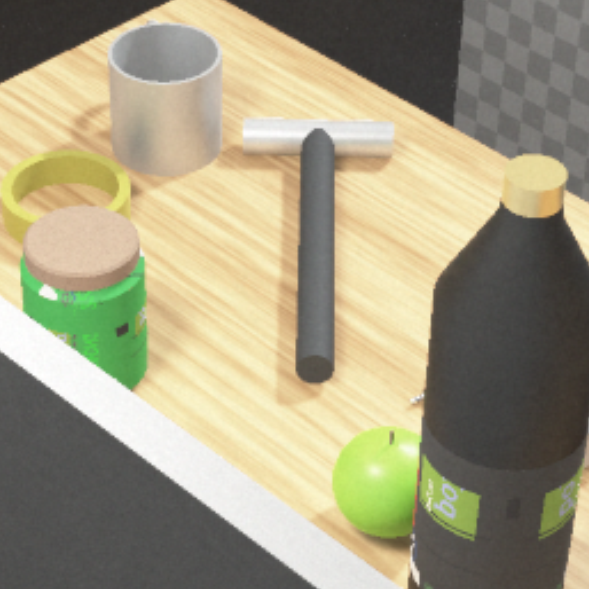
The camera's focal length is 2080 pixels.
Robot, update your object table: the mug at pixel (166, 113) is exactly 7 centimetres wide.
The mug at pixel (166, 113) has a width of 7 centimetres.
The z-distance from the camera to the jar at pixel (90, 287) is 112 centimetres.
